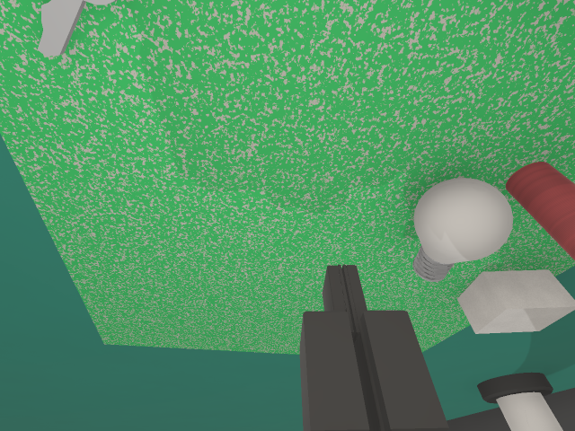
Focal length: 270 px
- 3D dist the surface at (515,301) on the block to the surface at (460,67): 15cm.
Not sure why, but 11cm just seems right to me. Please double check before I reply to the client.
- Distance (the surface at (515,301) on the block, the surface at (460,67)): 15cm.
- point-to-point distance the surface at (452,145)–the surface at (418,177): 2cm.
